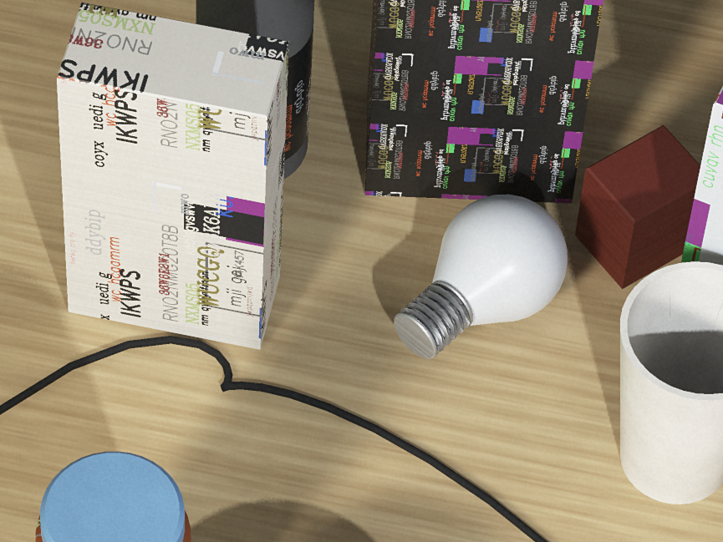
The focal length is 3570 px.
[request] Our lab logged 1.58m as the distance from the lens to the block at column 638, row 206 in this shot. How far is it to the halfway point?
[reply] 0.79m
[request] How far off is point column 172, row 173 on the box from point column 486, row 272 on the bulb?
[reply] About 0.16m
